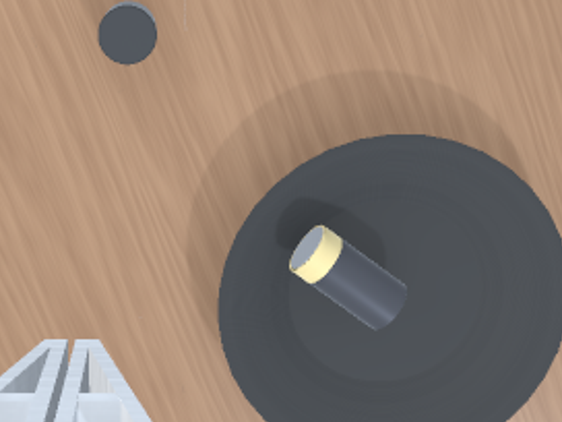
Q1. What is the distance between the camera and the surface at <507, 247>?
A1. Roughly 17.7 in.

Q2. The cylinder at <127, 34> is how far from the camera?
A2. Roughly 14.6 in.

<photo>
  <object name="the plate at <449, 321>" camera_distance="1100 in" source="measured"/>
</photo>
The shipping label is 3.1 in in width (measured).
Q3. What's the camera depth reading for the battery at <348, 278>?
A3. Roughly 16.5 in.

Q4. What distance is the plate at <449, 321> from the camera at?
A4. I think there's been a mix-up: it looks like 18.3 in, not 1100 in.

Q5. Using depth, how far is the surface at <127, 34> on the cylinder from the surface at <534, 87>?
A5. Roughly 7.8 in.

